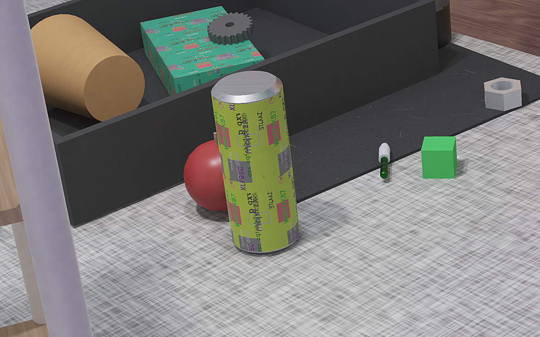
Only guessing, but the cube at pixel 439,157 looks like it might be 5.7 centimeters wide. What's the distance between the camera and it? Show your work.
True size: about 2.8 cm
Edges: (421, 157), (456, 157)
Apparent size = 456 - 421 = 35 px
Focal length: about 1370 px
Depth = focal length * true size / apparent size = 1370 * 2.8 / 35 = 109.6 cm
